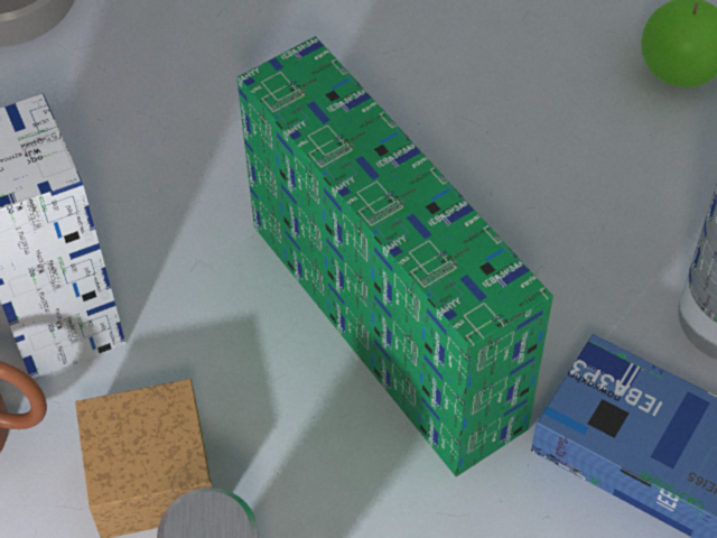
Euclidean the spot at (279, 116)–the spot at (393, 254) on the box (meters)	0.122
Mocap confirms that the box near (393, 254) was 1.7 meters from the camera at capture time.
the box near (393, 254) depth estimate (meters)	1.7
